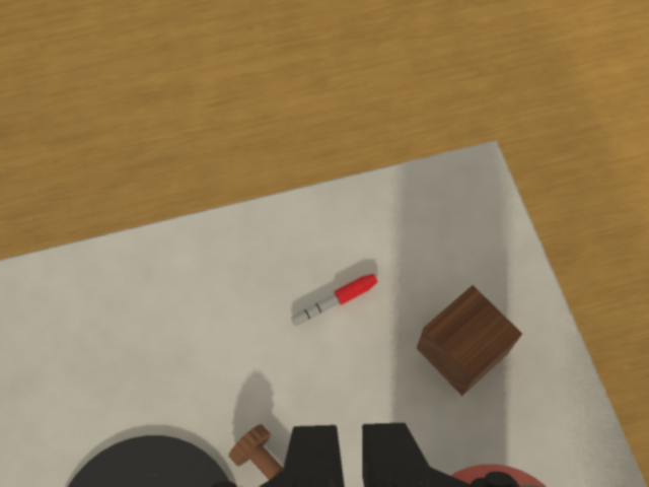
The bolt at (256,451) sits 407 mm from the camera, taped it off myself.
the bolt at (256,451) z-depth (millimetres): 407
